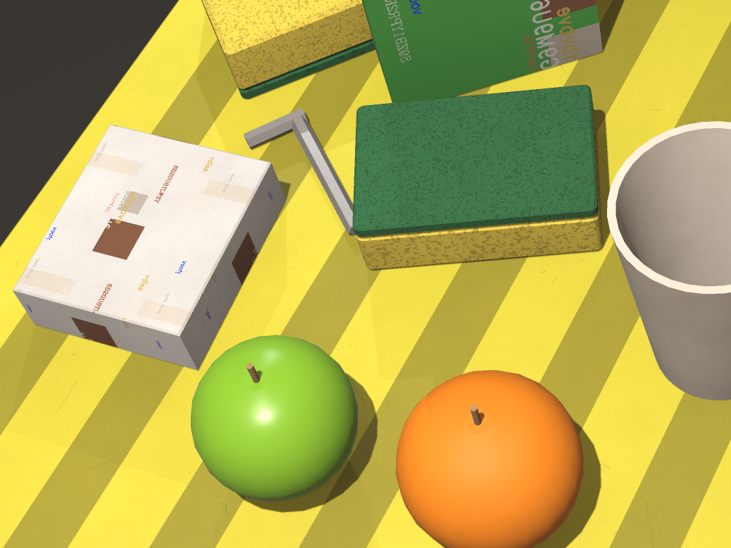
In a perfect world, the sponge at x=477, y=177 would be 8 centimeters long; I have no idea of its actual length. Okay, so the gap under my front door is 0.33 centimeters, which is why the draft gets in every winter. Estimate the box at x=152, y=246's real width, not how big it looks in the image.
roughly 8.1 centimeters
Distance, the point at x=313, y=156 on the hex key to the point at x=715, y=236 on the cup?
roughly 18.3 centimeters
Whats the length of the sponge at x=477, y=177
roughly 9.8 centimeters
